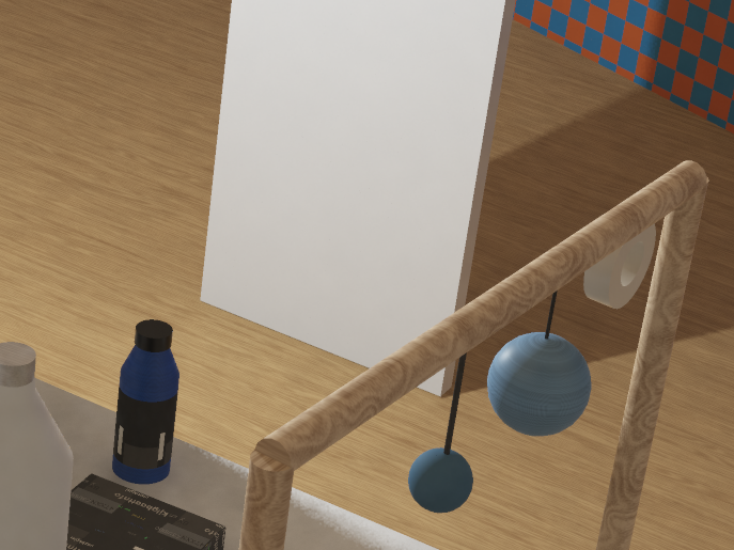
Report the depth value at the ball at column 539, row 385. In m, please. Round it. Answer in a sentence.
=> It's 1.5 m away.
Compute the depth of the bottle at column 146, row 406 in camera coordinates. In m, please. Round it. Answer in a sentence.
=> It's about 2 m away.
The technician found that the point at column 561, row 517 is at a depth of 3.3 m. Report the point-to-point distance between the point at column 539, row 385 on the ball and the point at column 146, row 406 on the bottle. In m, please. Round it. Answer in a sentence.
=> It comes to 0.5 m.
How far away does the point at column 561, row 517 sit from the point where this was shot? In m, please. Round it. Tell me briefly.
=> Using the given value, 3.3 m.
